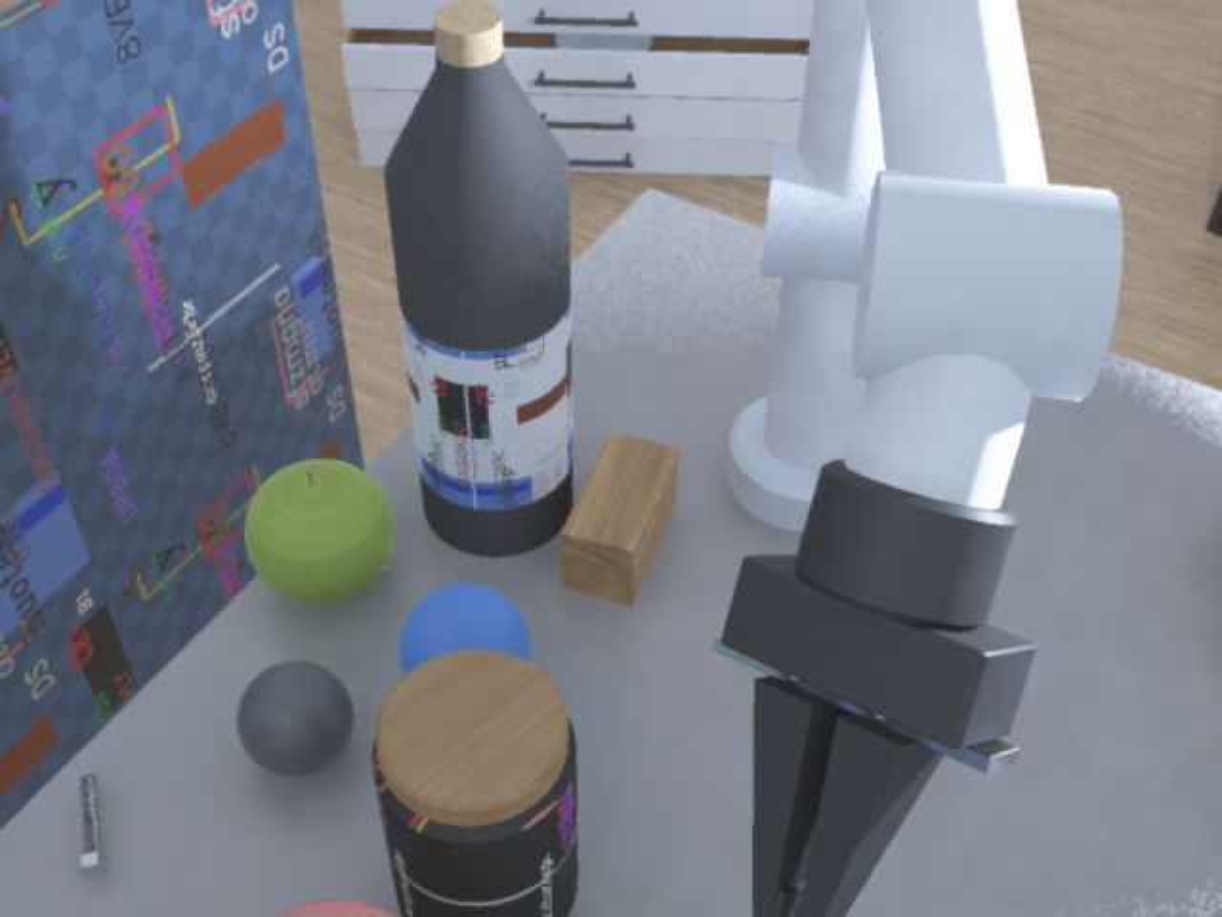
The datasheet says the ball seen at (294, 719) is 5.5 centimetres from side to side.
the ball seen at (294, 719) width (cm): 5.5
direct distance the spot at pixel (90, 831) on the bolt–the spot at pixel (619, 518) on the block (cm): 30.6
